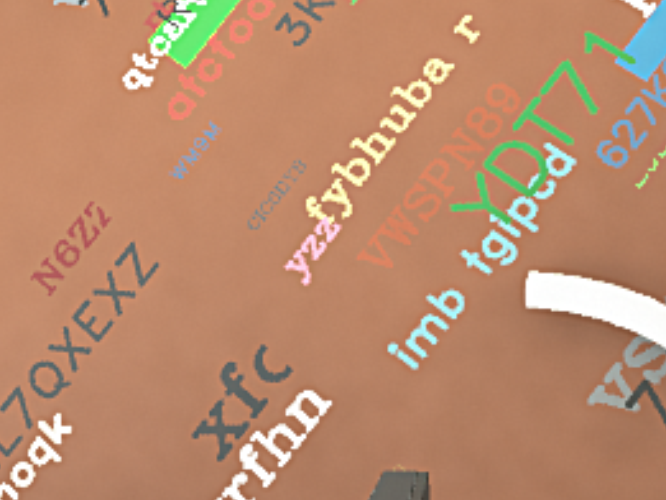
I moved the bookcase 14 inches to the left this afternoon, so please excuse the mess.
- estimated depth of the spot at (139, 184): 7 inches
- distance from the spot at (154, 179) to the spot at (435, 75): 3 inches
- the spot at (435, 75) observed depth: 6 inches
